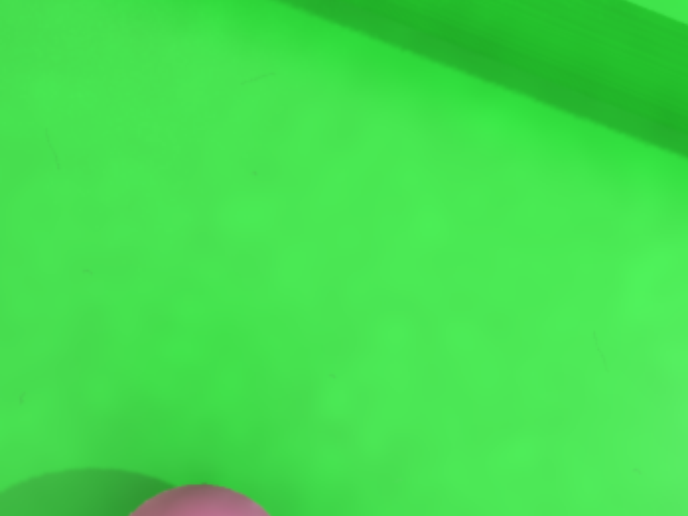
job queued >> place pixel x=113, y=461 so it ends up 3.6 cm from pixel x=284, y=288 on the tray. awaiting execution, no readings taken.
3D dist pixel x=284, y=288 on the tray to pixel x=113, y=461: 4.3 cm
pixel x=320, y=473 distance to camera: 18.3 cm
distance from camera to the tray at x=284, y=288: 18.6 cm
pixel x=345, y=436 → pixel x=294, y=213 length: 4.1 cm
